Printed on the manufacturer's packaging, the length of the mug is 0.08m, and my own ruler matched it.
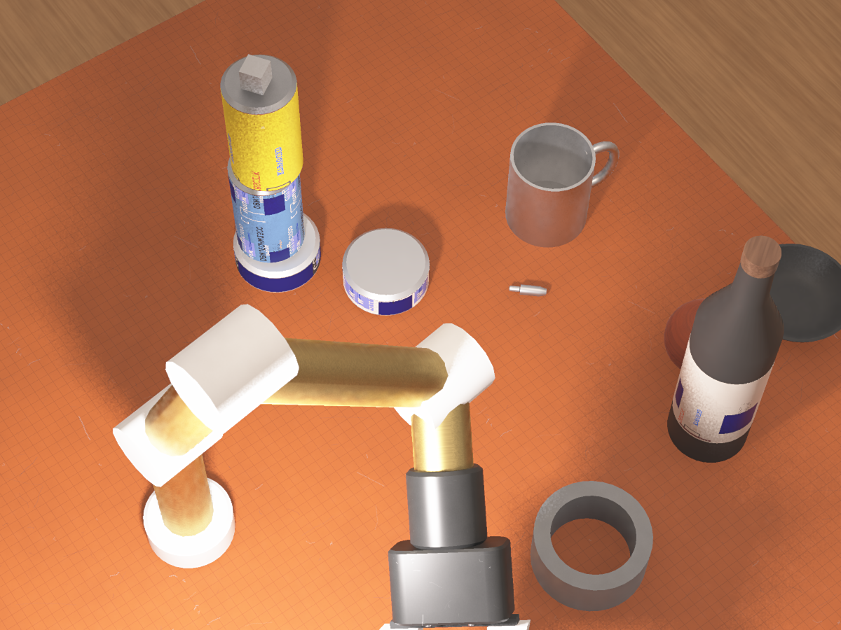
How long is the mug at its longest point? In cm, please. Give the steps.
Physical size = 8.0 cm (as stated)
There's nothing to calculate: the length is 8.0 cm.
